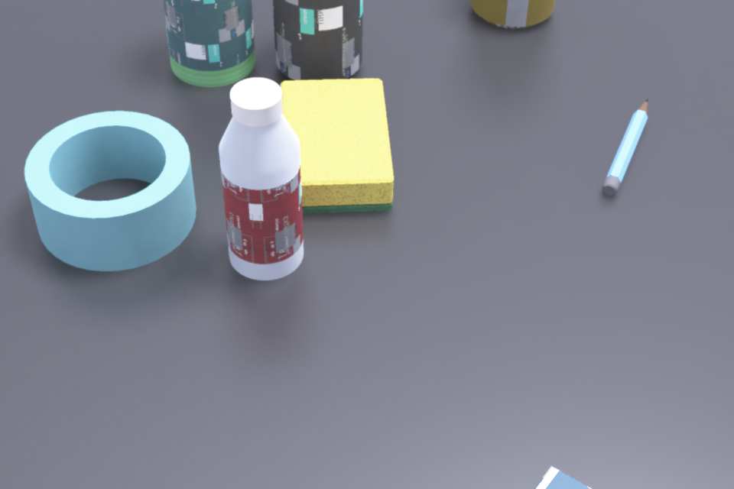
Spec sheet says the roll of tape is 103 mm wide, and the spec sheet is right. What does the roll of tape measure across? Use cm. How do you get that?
Actual size = 10.3 cm (as stated)
Answer: 10.3 cm
